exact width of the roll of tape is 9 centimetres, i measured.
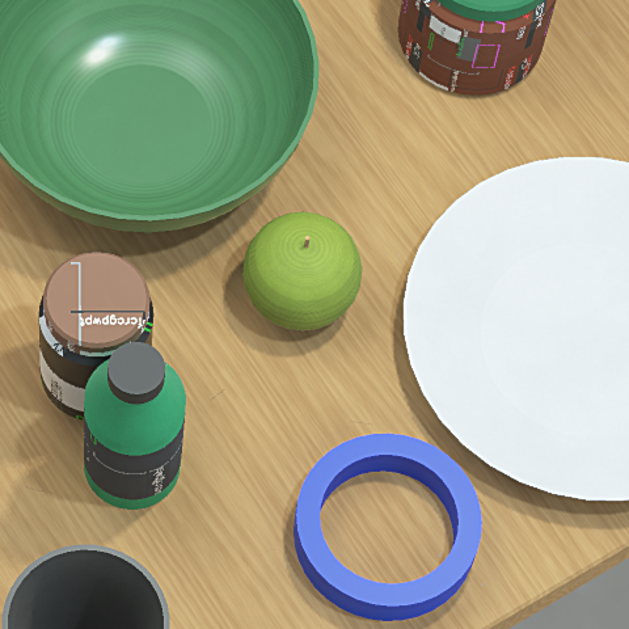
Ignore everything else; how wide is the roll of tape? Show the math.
Real size = 9.0 cm (from the question)
So the width is 9.0 cm.
